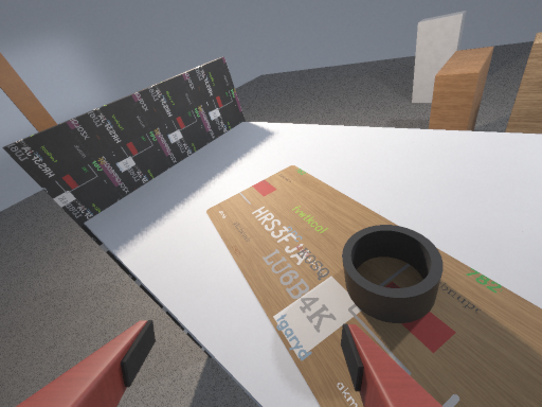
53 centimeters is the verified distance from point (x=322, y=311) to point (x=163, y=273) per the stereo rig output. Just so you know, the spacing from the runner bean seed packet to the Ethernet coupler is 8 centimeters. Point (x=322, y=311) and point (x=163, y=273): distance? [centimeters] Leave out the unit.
53
